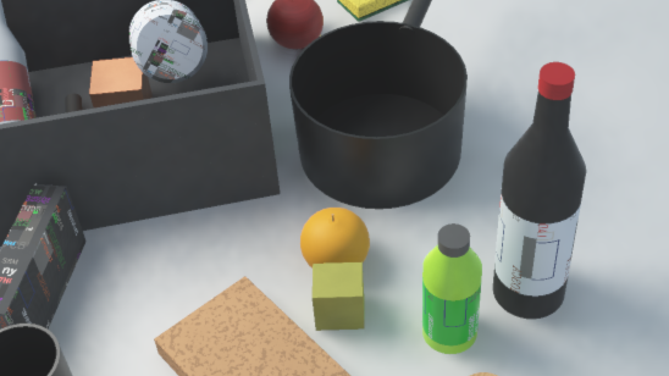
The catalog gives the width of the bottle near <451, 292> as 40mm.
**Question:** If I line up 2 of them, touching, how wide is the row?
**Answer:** That comes to 80mm.

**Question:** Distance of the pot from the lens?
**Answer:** 952mm.

